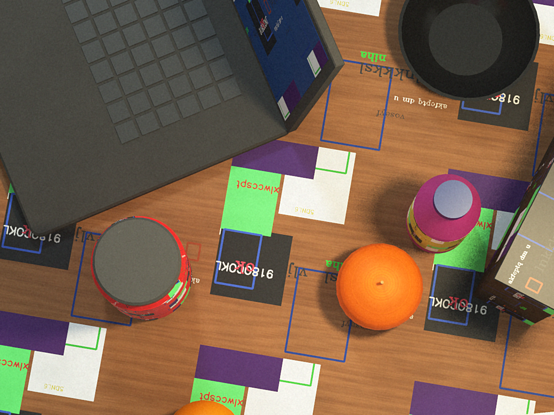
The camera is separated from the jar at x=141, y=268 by 1.54 m.
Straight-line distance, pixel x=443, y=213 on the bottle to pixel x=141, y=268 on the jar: 0.24 m.
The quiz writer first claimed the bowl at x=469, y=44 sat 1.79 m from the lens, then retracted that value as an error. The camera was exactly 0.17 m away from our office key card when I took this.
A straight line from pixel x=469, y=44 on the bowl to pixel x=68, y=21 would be 0.35 m long.
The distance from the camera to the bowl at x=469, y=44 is 1.7 m.
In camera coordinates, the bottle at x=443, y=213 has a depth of 1.53 m.
